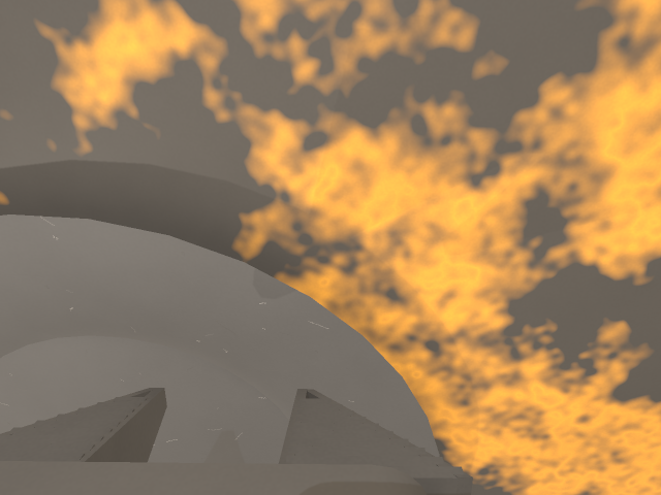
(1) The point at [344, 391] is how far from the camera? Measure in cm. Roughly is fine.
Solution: 16 centimeters
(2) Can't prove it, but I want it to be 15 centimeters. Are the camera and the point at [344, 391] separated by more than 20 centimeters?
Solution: No
